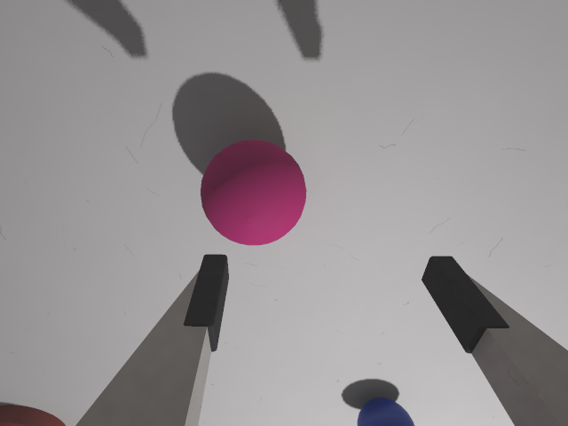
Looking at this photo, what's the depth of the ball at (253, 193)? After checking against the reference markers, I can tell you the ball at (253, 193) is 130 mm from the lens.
130 mm.
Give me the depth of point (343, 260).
Approximately 221 mm.
